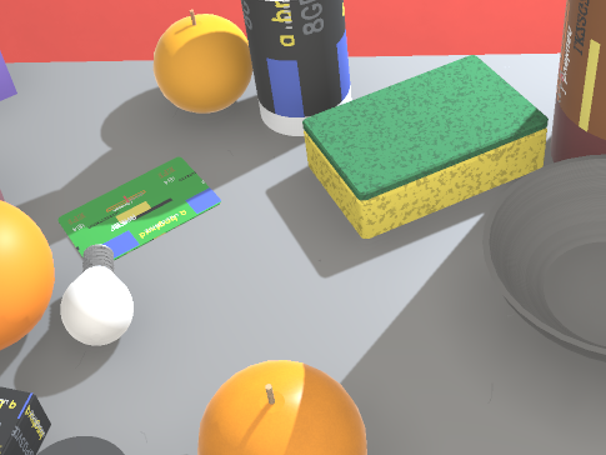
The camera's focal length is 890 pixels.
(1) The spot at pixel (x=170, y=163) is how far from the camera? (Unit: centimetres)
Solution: I'd say 55 cm.
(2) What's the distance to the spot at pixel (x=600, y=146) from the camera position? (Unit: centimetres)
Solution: Roughly 47 cm.
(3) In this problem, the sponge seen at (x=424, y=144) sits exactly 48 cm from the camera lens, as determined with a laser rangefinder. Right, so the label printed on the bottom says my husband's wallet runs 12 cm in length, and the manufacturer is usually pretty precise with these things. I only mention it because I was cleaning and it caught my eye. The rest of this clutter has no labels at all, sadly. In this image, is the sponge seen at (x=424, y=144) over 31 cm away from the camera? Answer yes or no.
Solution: yes
